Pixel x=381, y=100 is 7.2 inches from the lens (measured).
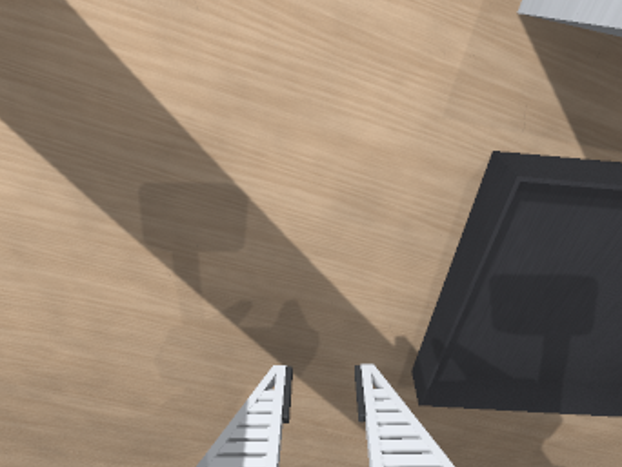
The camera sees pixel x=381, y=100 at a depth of 7.2 inches.
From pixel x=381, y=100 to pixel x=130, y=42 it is 4.6 inches.
